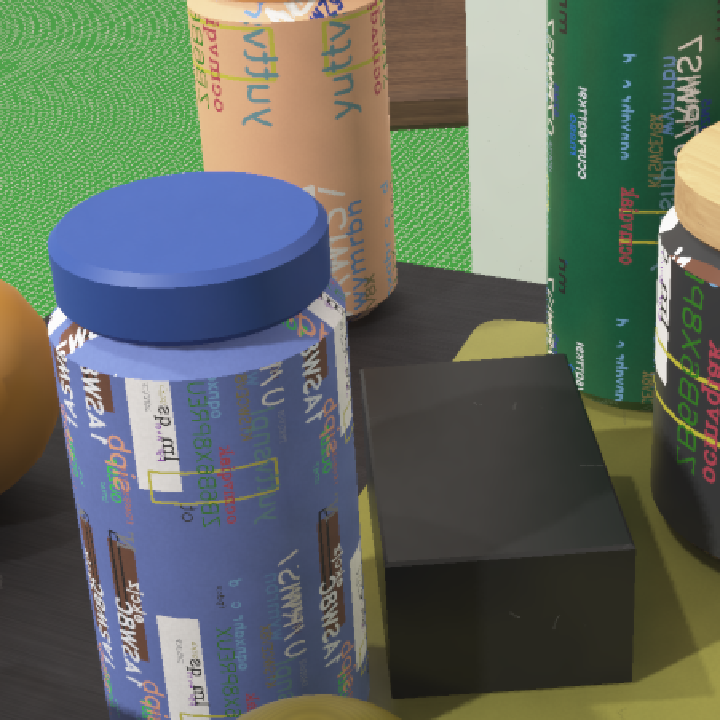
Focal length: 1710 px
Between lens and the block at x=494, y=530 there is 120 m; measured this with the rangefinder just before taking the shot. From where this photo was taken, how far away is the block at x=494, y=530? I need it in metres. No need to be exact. It looks closer to 0.39 m, so I'd double-check that 120 m.
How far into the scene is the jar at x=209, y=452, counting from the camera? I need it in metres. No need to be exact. Approx. 0.33 m
